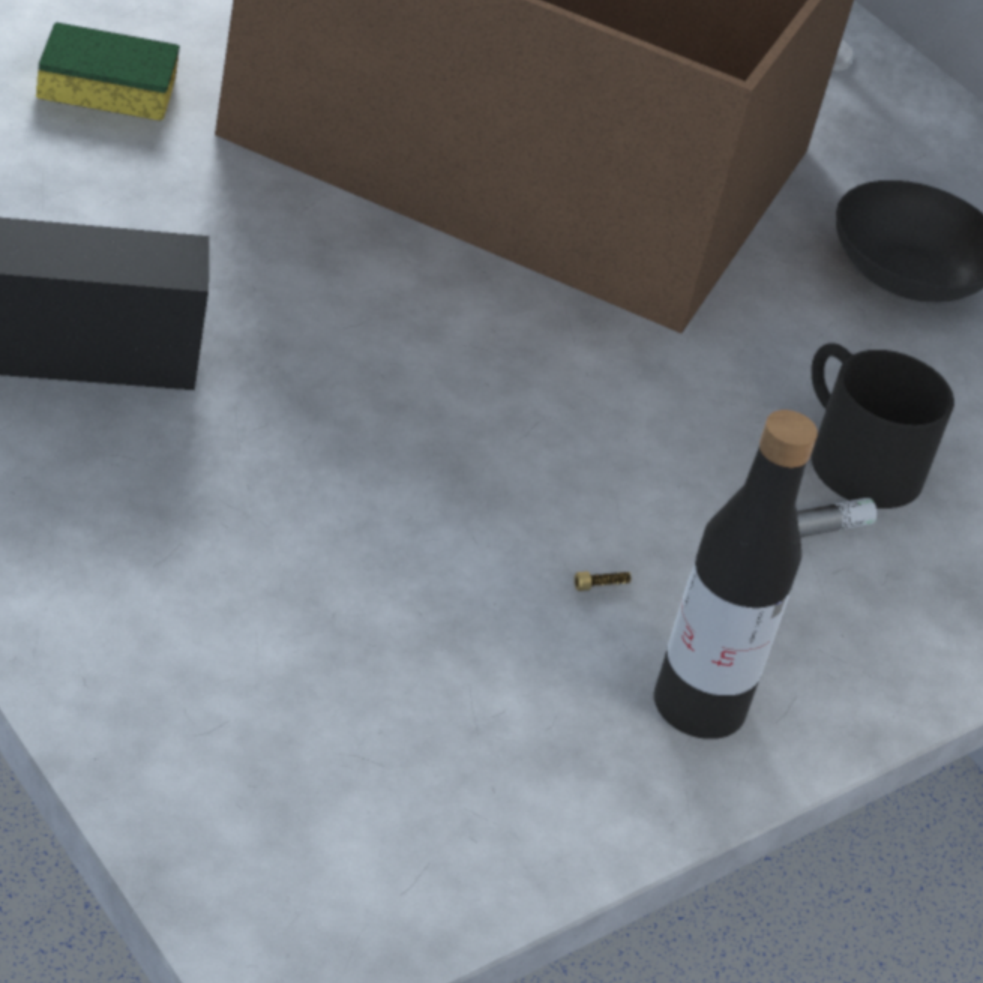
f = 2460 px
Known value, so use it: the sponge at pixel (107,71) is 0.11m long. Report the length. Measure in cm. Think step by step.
Real size ≈ 11.0 cm (given)
No estimate is needed, so the answer is 11.0 cm.
